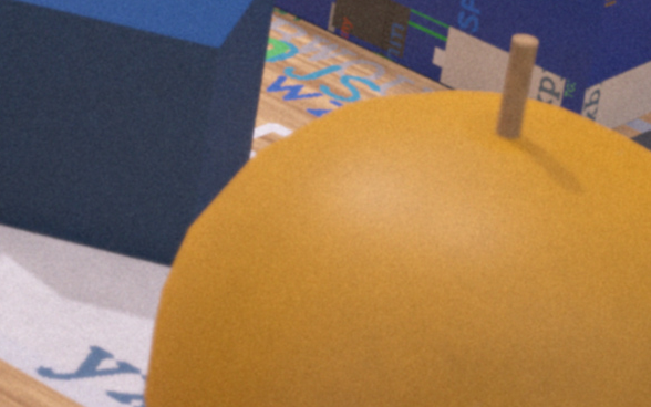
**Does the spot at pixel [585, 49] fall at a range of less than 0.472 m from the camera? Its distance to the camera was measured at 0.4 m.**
Yep

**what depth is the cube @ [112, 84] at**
0.361 m

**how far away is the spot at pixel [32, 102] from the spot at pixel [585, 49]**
0.066 m

